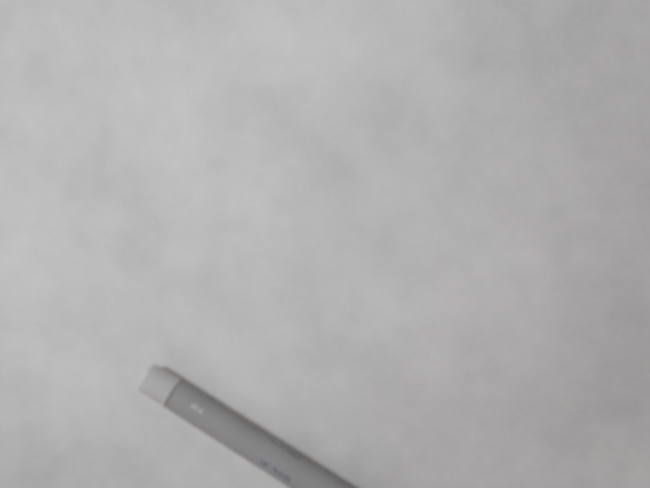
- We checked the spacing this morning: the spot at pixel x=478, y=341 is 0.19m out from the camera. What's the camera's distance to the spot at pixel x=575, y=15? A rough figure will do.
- 0.17m
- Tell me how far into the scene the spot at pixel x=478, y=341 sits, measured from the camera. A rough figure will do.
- 0.19m
